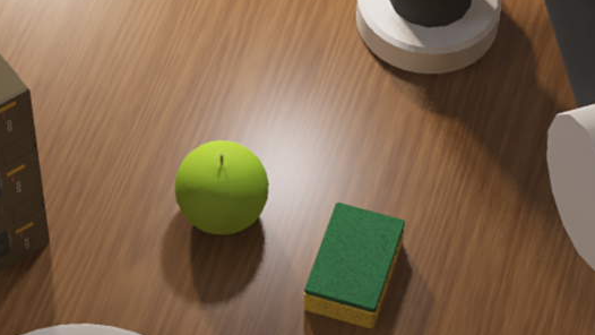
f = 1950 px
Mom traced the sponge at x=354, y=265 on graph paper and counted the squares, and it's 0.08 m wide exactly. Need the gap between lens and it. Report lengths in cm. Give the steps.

Real size = 8.0 cm (as stated)
Opposite edges: (318, 253), (390, 277)
Size in pixels = sqrt((390 - 318)^2 + (277 - 253)^2) = 76 px
Depth = focal length * real size / size in pixels = 1950 * 8.0 / 76 = 205.3 cm
